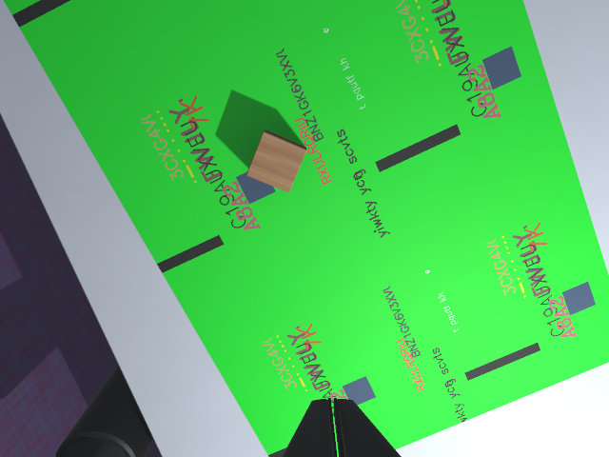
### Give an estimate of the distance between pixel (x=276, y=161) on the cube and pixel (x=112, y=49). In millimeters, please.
181 mm

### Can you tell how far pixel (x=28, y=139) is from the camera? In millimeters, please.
426 mm

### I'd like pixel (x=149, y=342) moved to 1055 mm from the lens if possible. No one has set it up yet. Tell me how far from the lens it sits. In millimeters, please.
481 mm

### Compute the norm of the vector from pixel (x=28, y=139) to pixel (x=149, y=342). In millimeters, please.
233 mm

